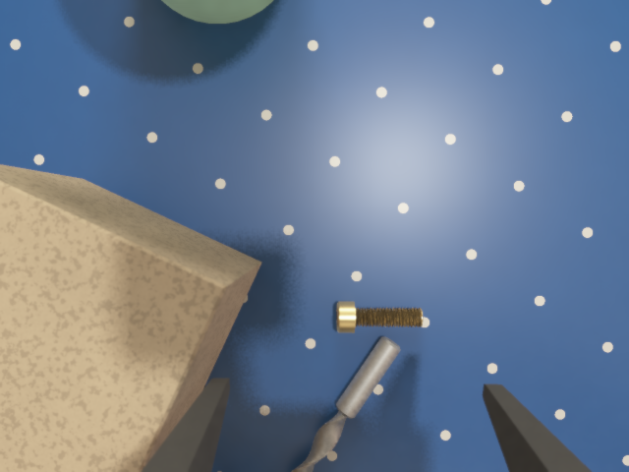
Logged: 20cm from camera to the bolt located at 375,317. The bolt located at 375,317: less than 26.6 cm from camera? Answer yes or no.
yes
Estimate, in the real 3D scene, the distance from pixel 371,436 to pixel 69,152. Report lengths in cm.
16.9 cm
